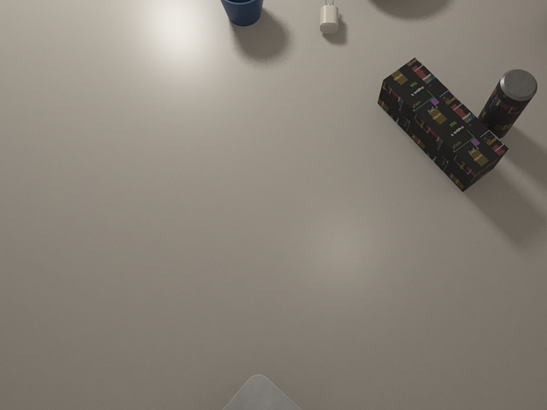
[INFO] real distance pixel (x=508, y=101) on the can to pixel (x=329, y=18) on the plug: 34.5 cm
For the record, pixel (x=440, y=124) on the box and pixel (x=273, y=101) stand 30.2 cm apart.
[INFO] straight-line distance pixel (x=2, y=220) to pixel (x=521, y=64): 97.1 cm
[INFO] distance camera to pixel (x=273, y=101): 108.6 cm
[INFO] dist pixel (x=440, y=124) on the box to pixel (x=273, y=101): 30.2 cm
